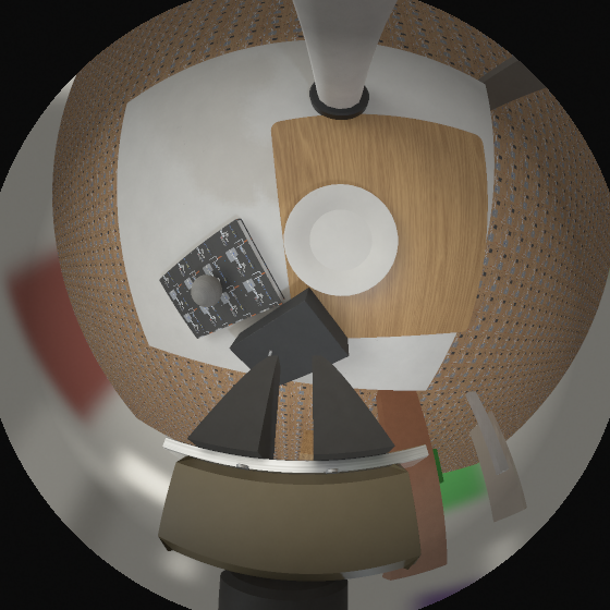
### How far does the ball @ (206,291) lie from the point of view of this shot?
29.9cm

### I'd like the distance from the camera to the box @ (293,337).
33cm

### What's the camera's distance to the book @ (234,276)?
33.6cm

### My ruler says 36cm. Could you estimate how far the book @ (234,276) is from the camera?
36cm

